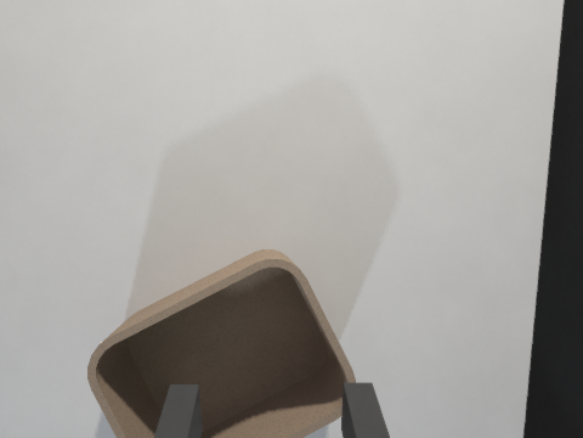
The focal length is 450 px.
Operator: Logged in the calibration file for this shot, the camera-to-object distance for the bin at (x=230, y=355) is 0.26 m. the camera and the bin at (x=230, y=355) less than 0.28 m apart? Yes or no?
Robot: Yes
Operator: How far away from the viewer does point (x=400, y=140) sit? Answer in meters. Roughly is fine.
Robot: About 0.27 m
